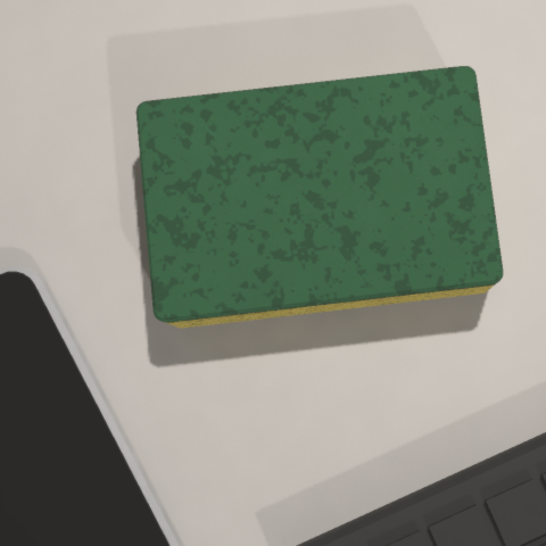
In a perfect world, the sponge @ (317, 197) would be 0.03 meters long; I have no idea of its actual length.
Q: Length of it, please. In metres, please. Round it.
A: 0.11 meters
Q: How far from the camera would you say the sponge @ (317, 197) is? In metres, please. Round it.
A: 0.27 meters
